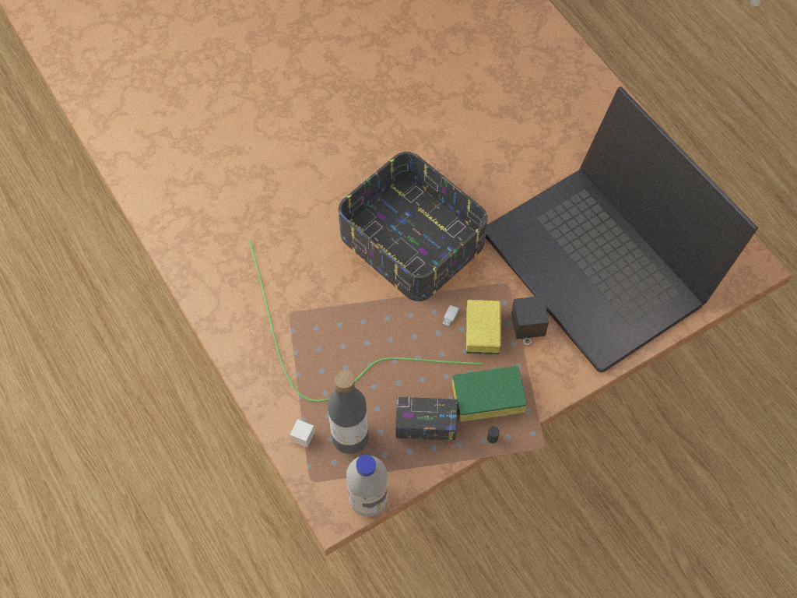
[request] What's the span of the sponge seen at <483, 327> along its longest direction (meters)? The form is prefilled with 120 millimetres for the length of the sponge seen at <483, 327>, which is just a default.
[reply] The longest visible dimension of the sponge seen at <483, 327> is 0.09 m.
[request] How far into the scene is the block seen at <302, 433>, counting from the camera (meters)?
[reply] The camera sees the block seen at <302, 433> at a depth of 1.93 m.
